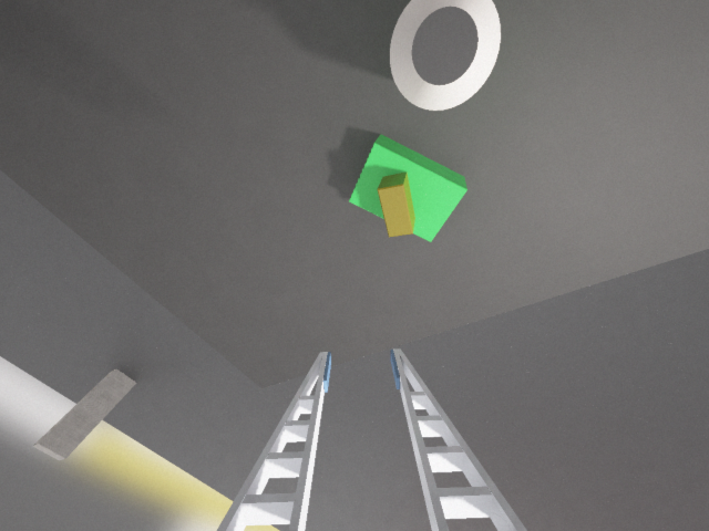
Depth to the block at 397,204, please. 30.1 cm.
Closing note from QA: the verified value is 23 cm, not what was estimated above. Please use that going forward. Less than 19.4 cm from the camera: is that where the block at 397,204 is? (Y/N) N.
